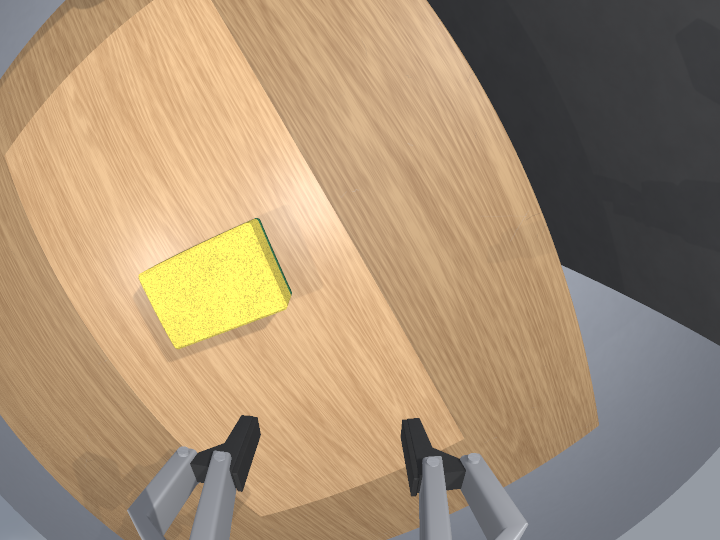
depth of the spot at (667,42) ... 7.9 inches
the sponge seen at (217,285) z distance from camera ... 9.5 inches
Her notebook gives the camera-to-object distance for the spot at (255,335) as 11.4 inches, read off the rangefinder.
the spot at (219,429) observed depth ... 12.4 inches
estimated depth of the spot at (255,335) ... 11.4 inches
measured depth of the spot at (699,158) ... 9.7 inches
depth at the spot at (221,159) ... 9.8 inches
